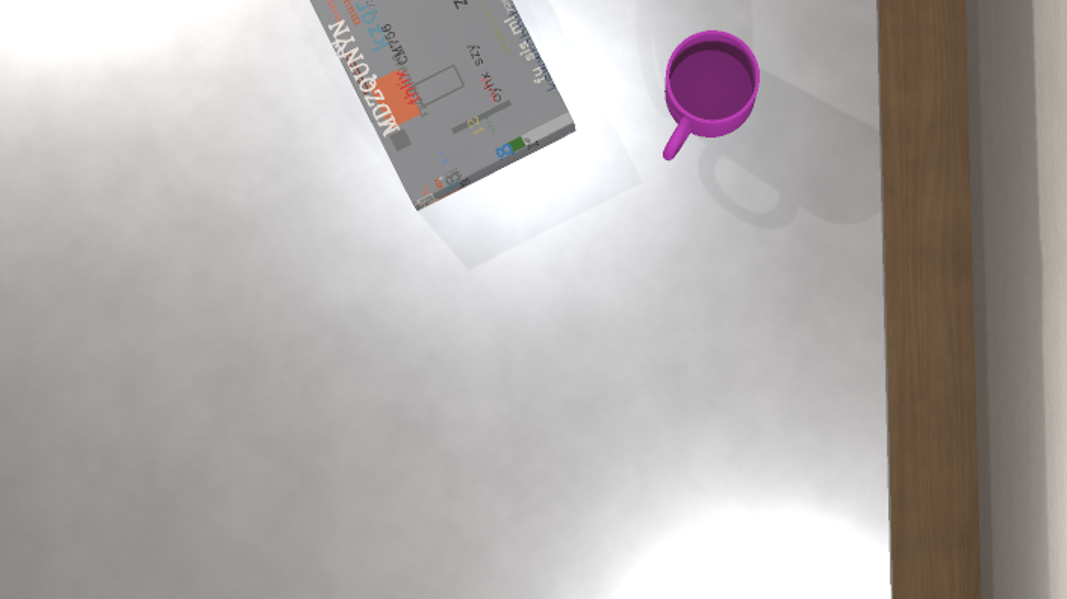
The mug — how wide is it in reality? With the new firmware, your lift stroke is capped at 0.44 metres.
That'd be about 0.08 metres.
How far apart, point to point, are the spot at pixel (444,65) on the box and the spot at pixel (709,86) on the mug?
They're about 0.24 metres apart.
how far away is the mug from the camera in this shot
The depth is 2.78 metres.
